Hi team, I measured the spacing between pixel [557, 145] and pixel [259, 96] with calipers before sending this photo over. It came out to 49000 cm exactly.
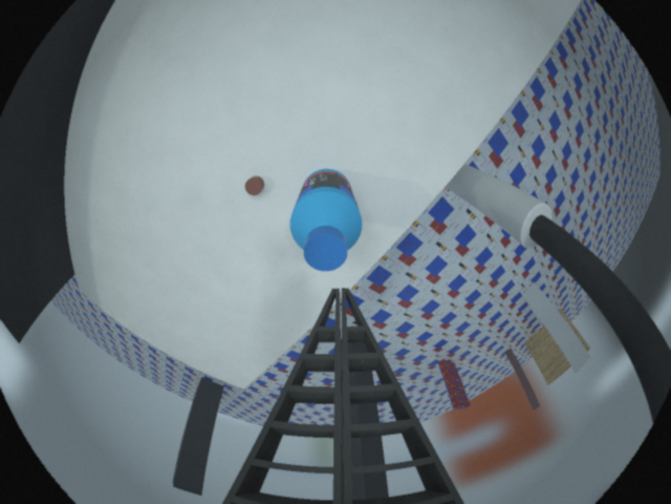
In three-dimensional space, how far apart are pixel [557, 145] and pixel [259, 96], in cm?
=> About 179.5 cm, going by the photo. Is 49000 cm a typo?
